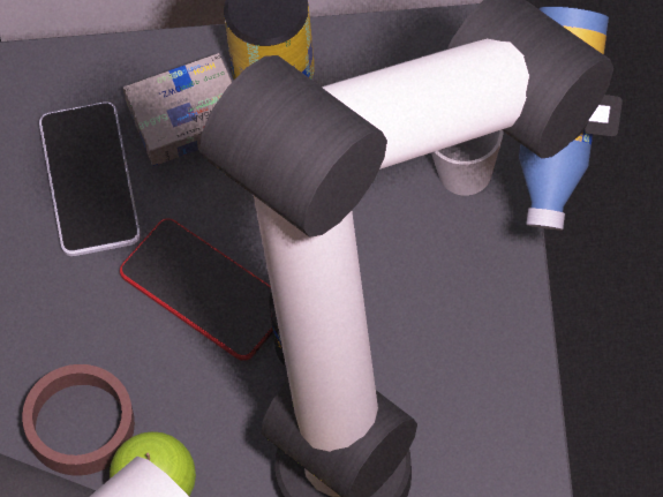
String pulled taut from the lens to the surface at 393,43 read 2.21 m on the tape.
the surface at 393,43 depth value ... 2.21 m
